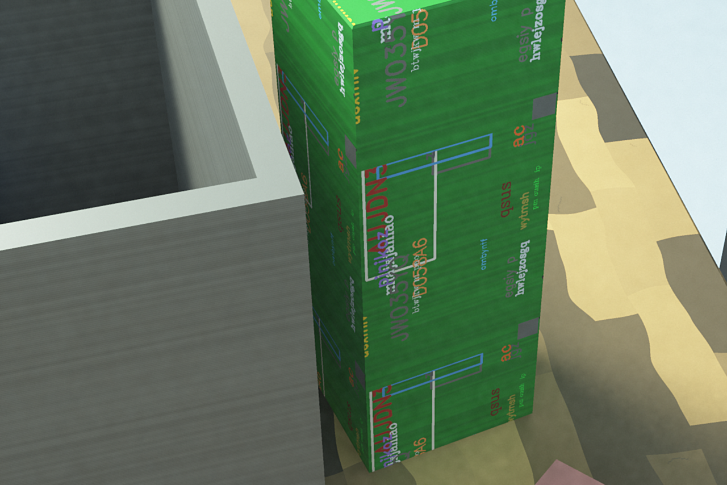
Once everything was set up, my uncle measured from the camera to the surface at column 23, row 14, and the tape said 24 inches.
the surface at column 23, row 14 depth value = 24 inches
